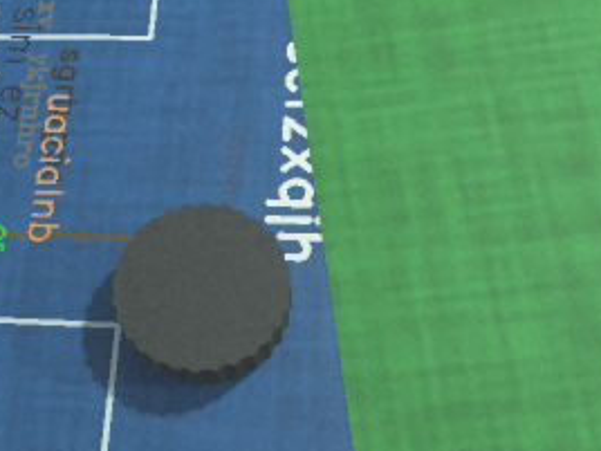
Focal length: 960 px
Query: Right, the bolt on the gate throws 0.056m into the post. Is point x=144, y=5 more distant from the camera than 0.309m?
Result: yes
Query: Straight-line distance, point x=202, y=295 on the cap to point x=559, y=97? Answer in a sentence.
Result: The segment joining point x=202, y=295 on the cap and point x=559, y=97 has a length of 0.145m.
